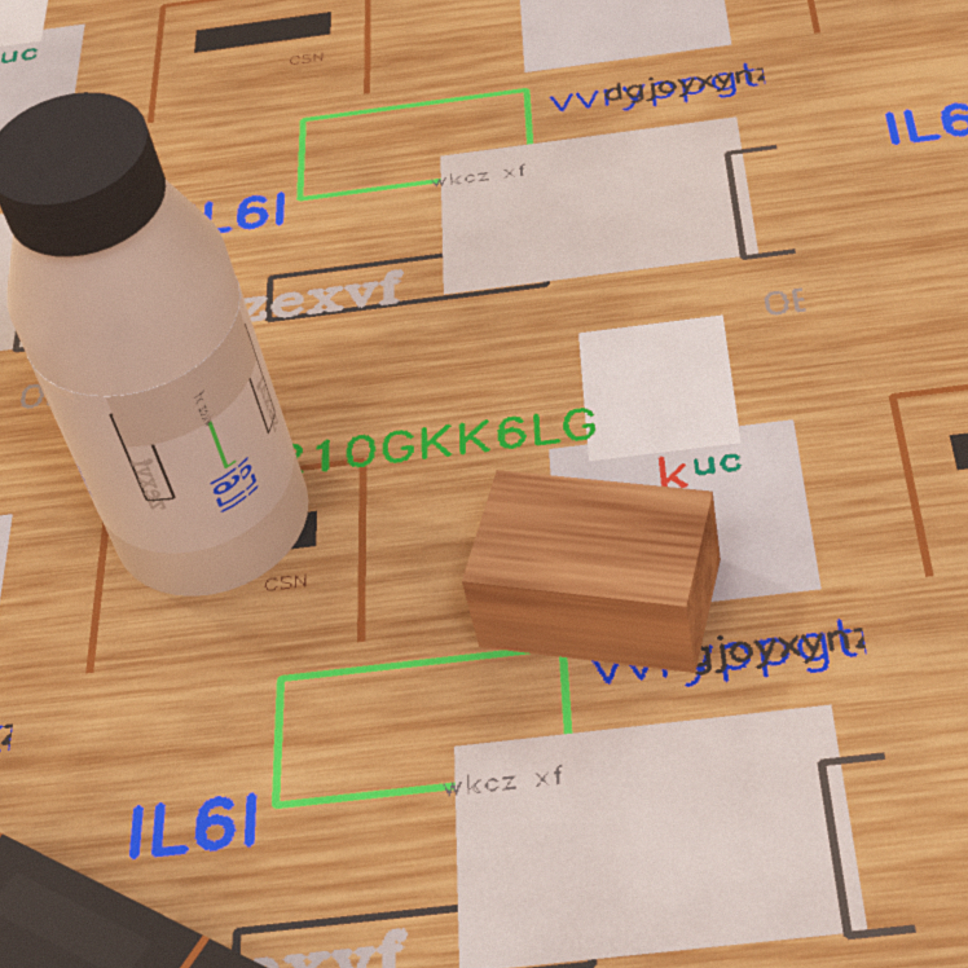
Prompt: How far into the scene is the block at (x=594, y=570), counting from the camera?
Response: 42.1 centimeters.

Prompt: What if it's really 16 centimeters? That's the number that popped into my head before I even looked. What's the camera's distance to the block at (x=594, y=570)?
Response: 42.1 centimeters.

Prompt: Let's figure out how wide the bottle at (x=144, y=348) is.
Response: 4.2 centimeters.

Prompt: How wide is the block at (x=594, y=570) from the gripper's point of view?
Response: 4.9 centimeters.

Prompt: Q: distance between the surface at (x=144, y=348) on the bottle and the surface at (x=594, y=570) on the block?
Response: 9.6 centimeters.

